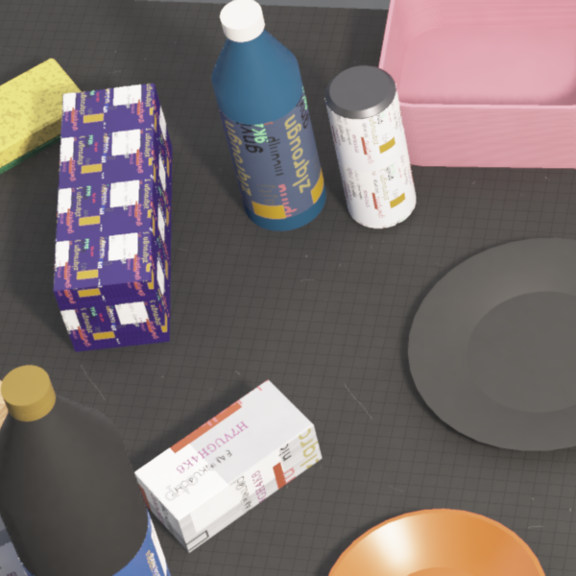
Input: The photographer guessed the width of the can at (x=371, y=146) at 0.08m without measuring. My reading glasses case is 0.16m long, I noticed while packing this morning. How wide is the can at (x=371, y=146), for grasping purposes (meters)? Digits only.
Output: 0.05
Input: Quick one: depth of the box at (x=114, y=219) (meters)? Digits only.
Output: 1.93
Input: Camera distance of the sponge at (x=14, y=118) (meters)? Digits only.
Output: 2.08
